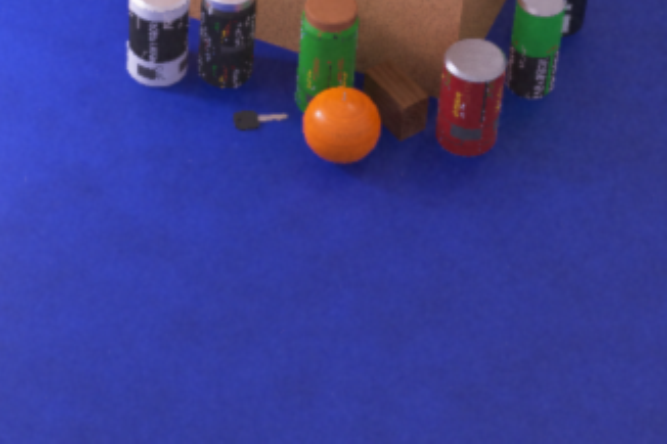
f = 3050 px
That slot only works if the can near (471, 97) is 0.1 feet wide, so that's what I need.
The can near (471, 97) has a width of 0.2 feet.
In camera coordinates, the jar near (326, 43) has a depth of 10.7 feet.
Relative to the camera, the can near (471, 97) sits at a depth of 10.7 feet.
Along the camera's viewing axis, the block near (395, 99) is 10.8 feet out.
